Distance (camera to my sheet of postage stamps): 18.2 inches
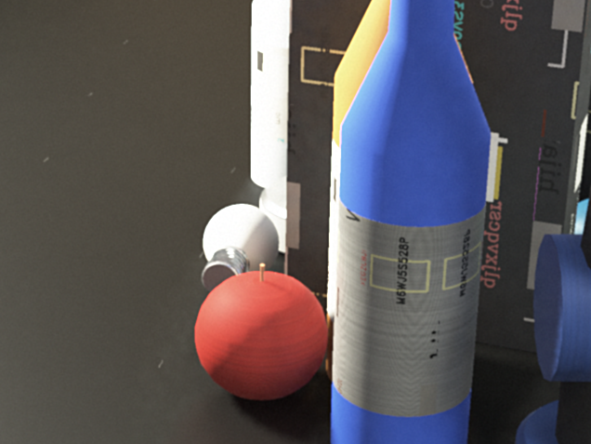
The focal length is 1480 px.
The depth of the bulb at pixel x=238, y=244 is 38 inches.
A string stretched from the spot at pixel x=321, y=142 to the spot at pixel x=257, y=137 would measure 9 inches.
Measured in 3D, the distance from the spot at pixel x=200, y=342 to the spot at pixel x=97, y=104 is 19.7 inches.
